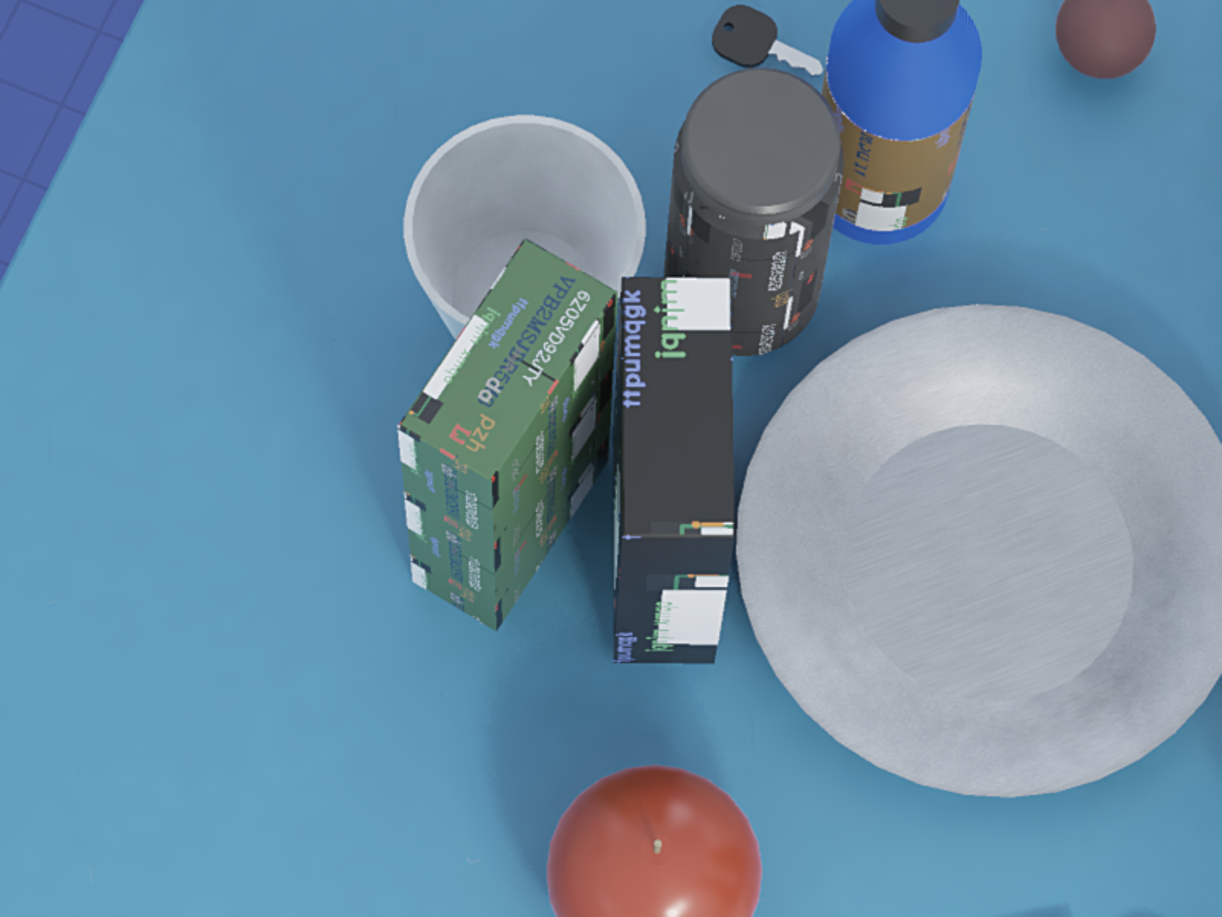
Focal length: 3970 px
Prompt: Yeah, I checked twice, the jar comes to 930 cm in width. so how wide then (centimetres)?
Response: Roughly 6 cm. The 930 cm figure must have the wrong number or unit.

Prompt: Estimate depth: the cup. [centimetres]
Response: 154 cm

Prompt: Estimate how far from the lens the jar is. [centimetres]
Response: 141 cm

